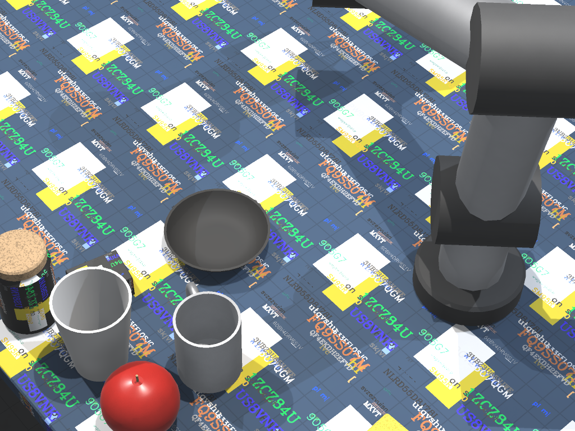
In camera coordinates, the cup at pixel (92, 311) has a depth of 1.3 m.
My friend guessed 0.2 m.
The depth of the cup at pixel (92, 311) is 1.3 m.
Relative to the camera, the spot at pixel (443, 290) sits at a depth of 1.4 m.
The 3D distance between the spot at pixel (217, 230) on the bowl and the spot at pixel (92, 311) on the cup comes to 0.2 m.
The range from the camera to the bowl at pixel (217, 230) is 1.5 m.
